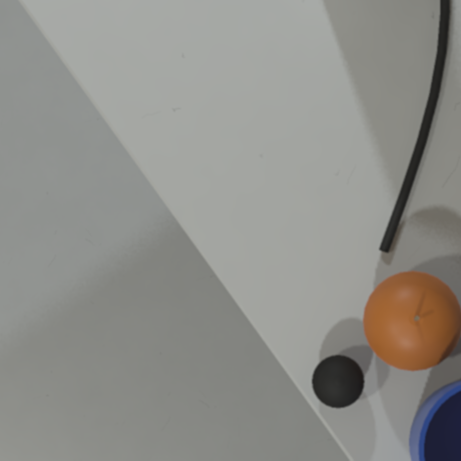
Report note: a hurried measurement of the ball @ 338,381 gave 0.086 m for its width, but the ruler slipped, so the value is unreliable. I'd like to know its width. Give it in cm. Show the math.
Distance from the camera ~ 80.3 cm
Edges: (319, 362), (356, 399)
Size in the image = sqrt((356 - 319)**2 + (399 - 362)**2) = 52 px
Focal length ~ 1340 px
True size = distance from the camera * size in the image / focal length = 80.3 * 52 / 1340 = 3.1 cm
